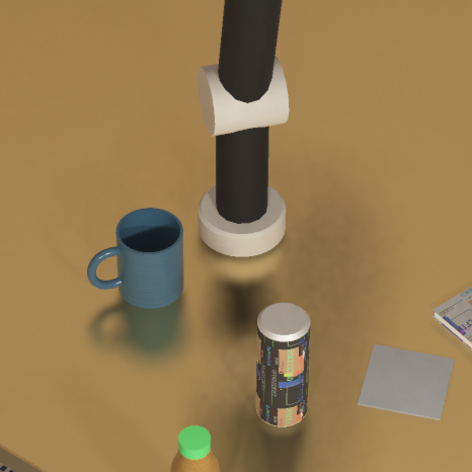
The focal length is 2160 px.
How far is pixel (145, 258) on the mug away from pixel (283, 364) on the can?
About 0.22 m.

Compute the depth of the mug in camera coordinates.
About 2.3 m.

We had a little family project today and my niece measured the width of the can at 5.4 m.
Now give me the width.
About 0.05 m, going by the photo. Is 5.4 m a typo?

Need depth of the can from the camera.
About 2.15 m.

